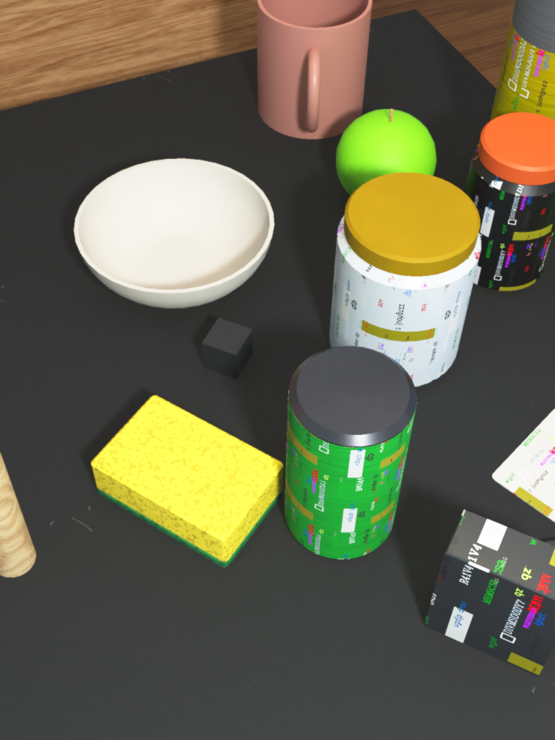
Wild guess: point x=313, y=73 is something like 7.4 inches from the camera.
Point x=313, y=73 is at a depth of 29.7 inches.
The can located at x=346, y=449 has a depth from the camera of 19.3 inches.
